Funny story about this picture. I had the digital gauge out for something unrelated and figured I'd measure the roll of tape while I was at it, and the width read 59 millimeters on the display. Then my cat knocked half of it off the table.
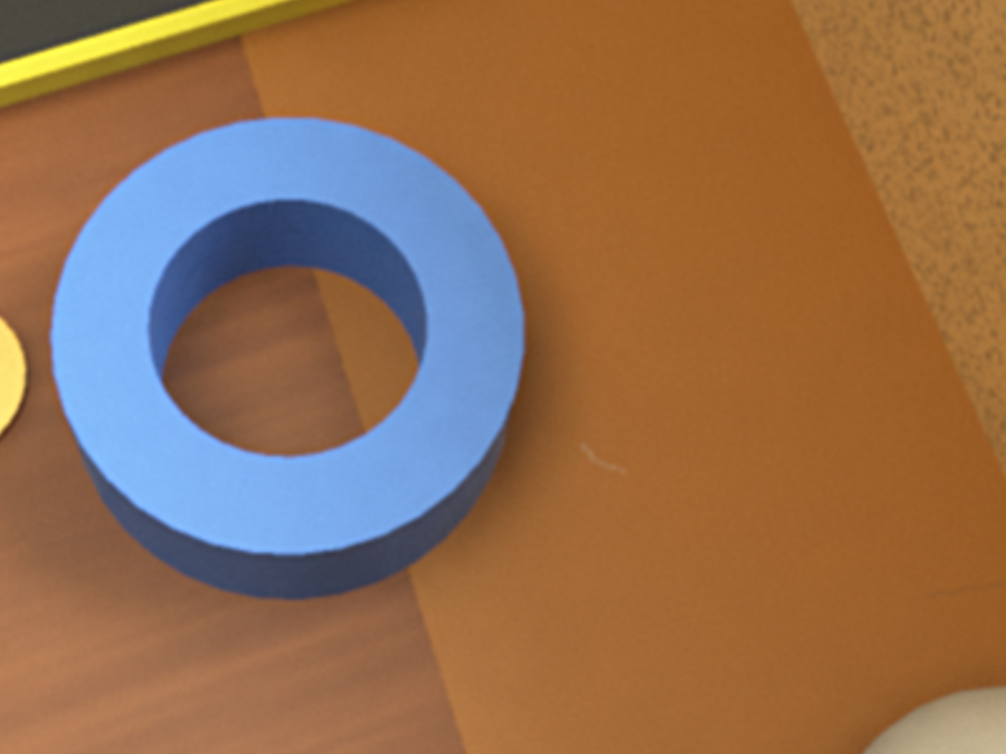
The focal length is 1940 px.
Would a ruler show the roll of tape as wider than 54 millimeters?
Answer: yep
